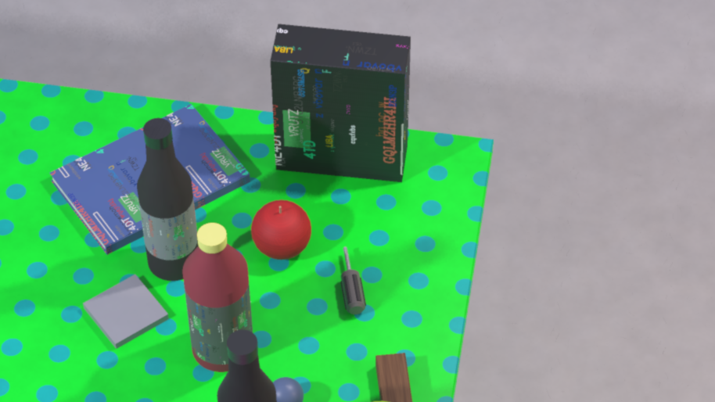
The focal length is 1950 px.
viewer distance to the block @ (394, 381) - 2.13 m
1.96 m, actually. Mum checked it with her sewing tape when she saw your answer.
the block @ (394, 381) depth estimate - 1.96 m
